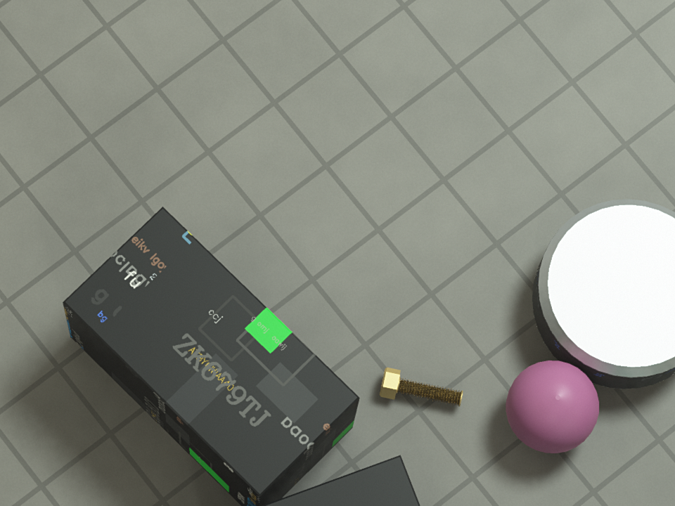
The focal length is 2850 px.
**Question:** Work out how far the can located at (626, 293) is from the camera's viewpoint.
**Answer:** 132 centimetres

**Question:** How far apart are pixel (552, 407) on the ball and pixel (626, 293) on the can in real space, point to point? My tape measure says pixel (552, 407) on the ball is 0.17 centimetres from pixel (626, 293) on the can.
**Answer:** 0.17 centimetres can't be right. It looks like about 7 centimetres.

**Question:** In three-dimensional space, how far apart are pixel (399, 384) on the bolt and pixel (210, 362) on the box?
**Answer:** 11 centimetres

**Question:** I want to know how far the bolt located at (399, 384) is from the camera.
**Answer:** 133 centimetres

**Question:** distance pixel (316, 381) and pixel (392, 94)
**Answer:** 18 centimetres

